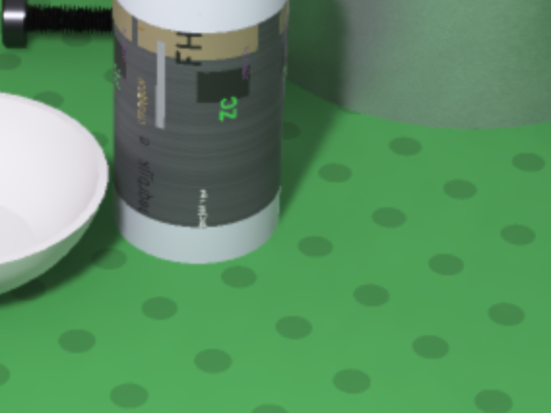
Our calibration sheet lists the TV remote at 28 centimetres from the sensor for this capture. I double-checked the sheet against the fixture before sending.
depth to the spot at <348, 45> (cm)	82.6
